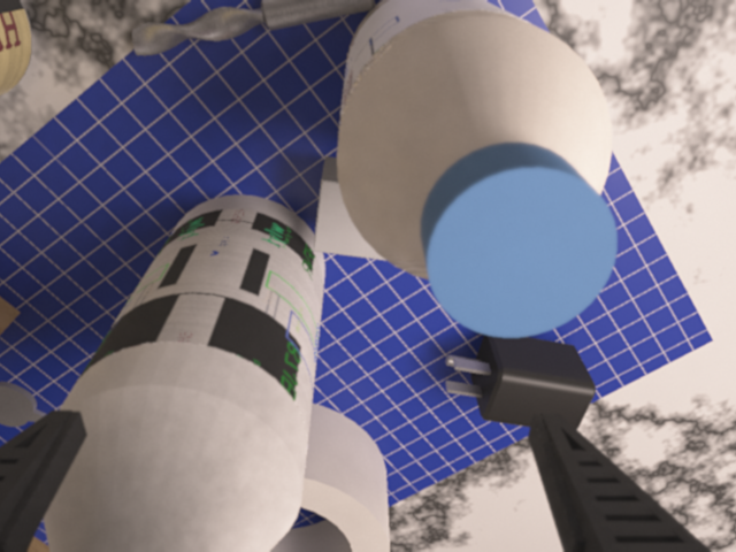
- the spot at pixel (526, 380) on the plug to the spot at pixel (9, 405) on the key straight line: 24.1 cm
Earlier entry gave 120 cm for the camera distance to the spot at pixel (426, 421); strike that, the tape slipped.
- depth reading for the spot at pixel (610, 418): 31.1 cm
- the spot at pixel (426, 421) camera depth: 31 cm
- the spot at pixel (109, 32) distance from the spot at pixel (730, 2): 22.3 cm
